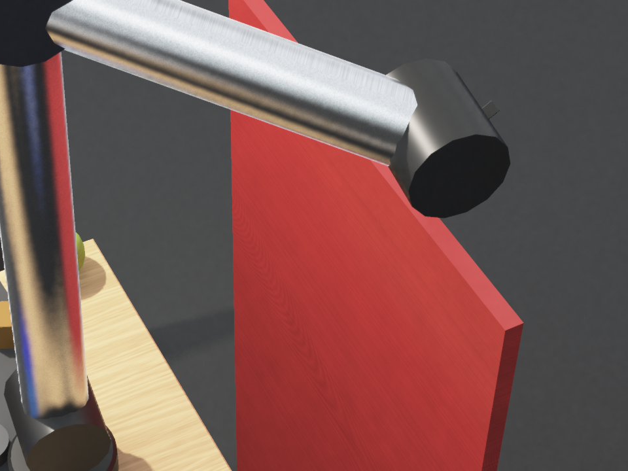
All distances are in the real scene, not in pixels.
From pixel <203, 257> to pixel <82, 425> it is 4 ft.
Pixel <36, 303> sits 5 ft from the camera.
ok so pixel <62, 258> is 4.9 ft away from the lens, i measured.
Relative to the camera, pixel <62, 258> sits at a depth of 4.9 ft.
